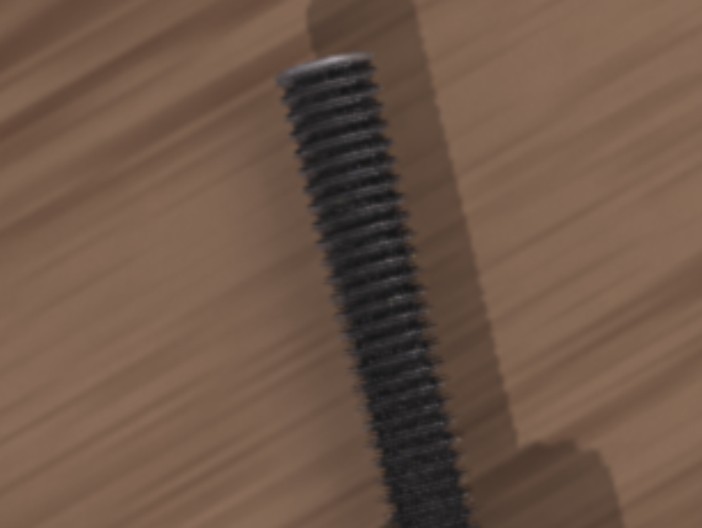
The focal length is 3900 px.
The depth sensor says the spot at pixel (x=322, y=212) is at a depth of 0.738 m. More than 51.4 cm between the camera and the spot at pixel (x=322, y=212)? Yes.
